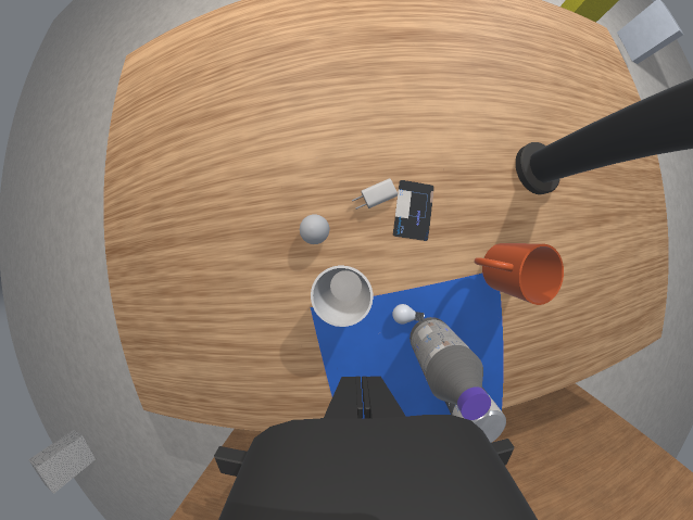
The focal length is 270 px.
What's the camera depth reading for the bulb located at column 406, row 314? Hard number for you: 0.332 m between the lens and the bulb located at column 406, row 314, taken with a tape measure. The camera is 0.332 m from the bulb located at column 406, row 314.
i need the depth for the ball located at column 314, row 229 0.321 m from the camera.
